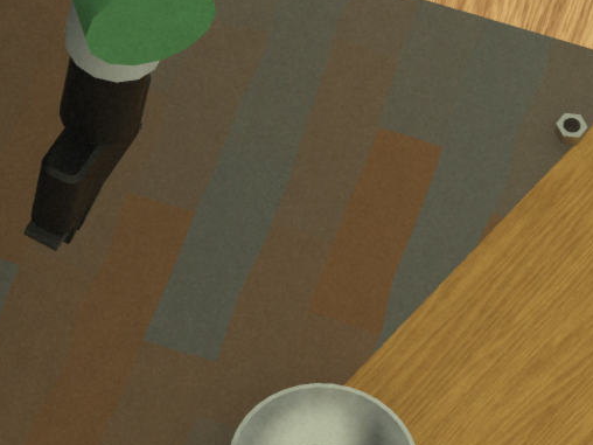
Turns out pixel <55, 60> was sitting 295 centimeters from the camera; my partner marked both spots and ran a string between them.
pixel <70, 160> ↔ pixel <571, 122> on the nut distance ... 58 centimeters
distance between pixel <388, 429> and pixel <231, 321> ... 16 centimeters
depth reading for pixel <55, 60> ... 295 centimeters
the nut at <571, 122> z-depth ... 294 centimeters
